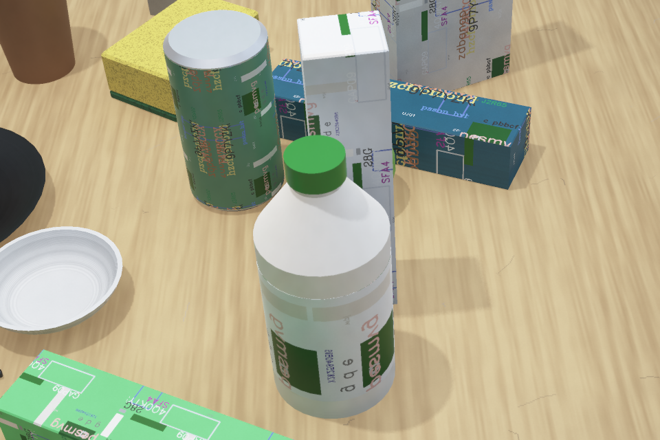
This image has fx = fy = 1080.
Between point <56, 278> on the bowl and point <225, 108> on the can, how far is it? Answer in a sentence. From point <225, 108> on the can to point <56, 278> on the bowl it is 0.154 m.
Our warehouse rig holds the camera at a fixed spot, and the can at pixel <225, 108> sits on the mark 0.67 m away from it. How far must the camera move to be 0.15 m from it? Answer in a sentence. That comes to 0.52 m.
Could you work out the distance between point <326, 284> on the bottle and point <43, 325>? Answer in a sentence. As the crow flies, point <326, 284> on the bottle to point <43, 325> is 0.218 m.
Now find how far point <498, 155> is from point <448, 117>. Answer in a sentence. Measured in 3D, the distance from point <448, 117> to point <498, 155> is 0.045 m.
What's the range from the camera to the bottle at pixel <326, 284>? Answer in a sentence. In camera coordinates, the bottle at pixel <326, 284> has a depth of 0.525 m.
